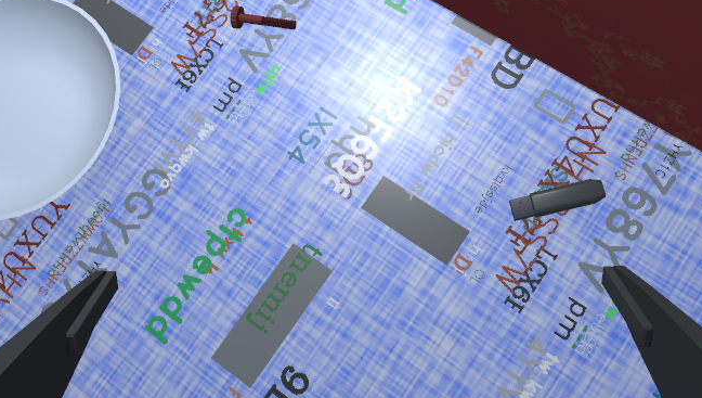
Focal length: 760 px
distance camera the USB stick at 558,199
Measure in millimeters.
432 mm
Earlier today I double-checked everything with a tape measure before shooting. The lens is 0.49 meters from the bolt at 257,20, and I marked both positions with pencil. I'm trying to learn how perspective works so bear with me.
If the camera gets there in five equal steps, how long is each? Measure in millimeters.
98 mm
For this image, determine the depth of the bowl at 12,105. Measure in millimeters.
511 mm
